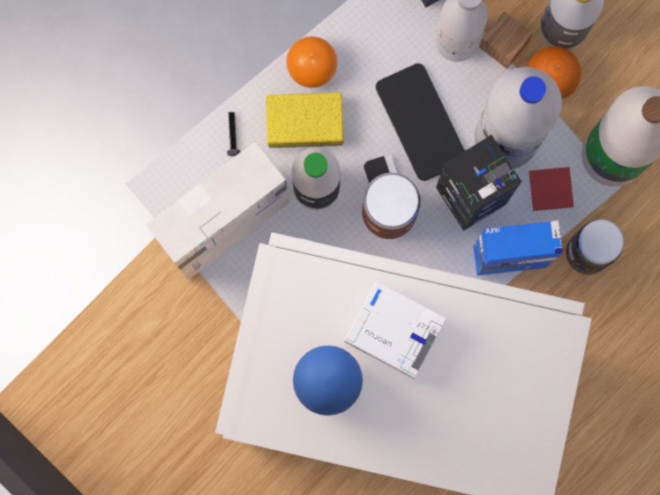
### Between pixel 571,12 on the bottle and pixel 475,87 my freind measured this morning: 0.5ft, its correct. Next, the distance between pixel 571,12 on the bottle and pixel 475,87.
0.5ft

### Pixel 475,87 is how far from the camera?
5.9ft

